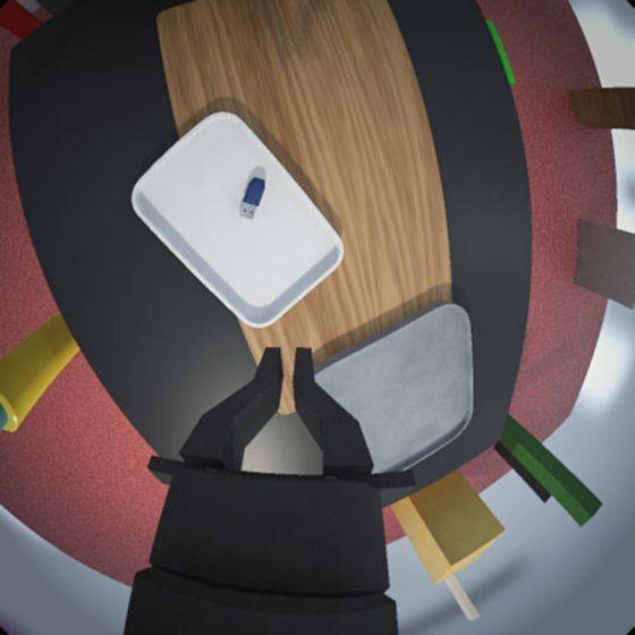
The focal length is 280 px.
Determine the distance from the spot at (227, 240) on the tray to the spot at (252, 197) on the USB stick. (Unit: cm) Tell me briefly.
Around 4.2 cm, point to point.
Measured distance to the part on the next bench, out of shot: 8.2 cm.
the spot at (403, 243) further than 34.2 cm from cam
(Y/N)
N
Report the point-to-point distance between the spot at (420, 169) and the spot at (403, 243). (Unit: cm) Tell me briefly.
Approximately 8 cm.
